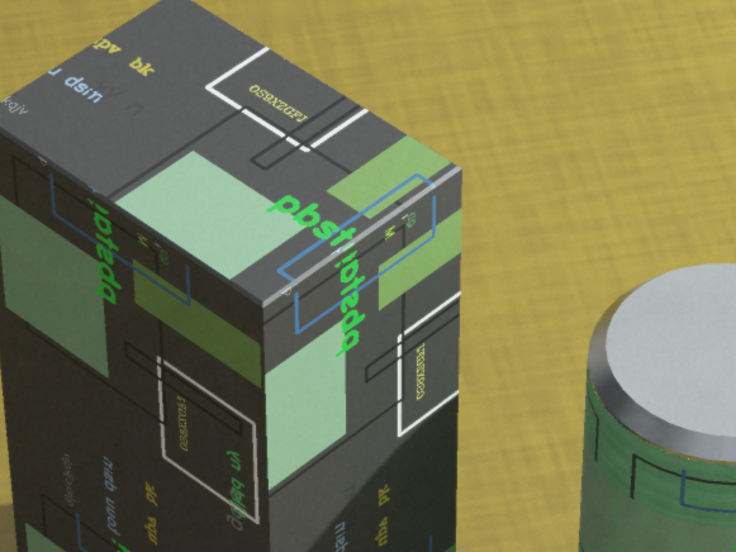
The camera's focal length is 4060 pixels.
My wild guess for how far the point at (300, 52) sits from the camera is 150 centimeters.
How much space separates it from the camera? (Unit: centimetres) Around 120.9 centimeters
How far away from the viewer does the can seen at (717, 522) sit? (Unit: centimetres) Around 93 centimeters
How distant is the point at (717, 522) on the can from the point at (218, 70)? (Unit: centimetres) Around 15.6 centimeters
